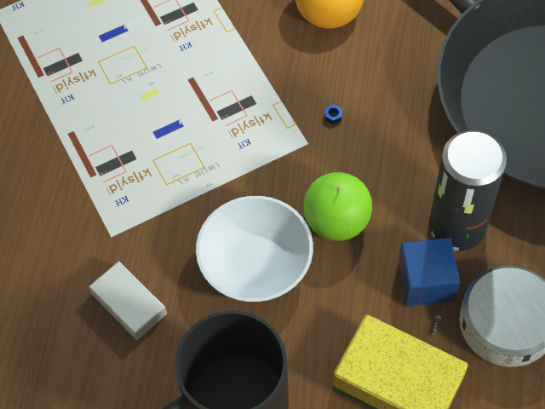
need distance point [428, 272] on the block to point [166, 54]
They're about 0.364 m apart.
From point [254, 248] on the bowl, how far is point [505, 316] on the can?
approx 0.236 m
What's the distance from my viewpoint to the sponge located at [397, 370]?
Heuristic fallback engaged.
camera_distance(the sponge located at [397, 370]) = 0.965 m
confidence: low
Close to 0.997 m.
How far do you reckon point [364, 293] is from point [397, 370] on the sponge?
Around 0.097 m.
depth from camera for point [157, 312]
It's 1.047 m away.
